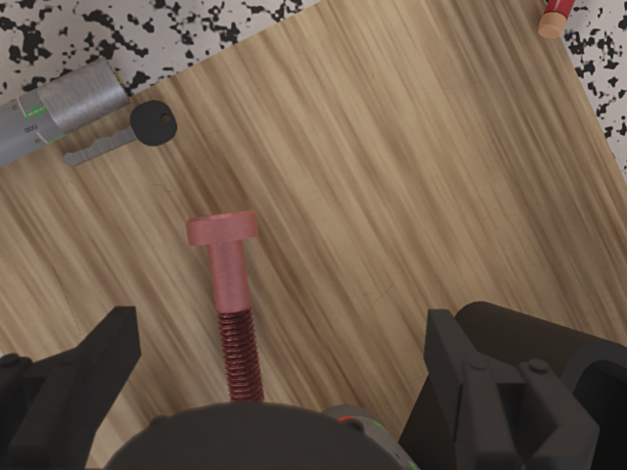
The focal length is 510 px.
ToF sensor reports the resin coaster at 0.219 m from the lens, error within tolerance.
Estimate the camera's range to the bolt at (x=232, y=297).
0.217 m
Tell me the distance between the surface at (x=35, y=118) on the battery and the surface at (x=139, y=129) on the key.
0.041 m
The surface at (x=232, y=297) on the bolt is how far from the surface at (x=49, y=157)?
0.101 m
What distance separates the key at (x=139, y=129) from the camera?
0.225 m
